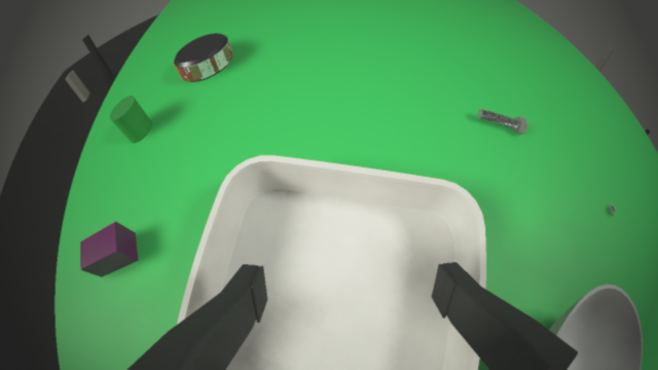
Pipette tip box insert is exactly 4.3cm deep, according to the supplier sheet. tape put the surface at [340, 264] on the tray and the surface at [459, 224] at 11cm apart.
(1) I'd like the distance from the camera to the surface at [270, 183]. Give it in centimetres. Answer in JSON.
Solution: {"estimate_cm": 23.6}
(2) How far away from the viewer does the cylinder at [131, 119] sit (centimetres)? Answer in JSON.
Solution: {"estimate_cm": 26.6}
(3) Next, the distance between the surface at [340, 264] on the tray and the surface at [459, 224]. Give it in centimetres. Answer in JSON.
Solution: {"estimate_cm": 11}
